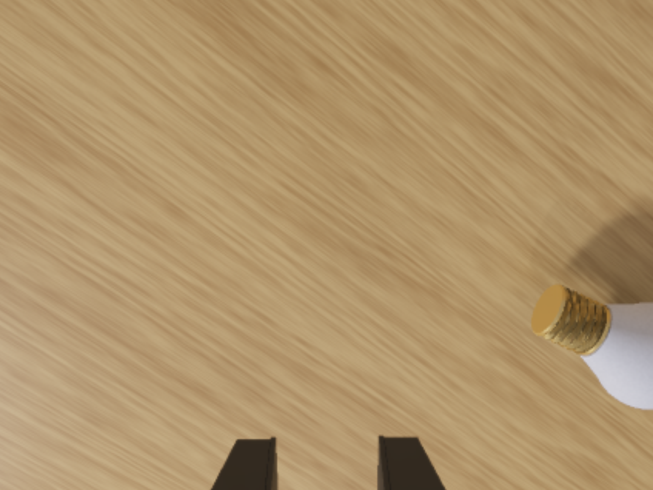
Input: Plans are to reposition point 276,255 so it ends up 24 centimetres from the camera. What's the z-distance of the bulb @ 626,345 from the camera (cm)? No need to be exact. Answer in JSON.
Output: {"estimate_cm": 19}
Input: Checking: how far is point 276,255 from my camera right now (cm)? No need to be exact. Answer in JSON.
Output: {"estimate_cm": 20}
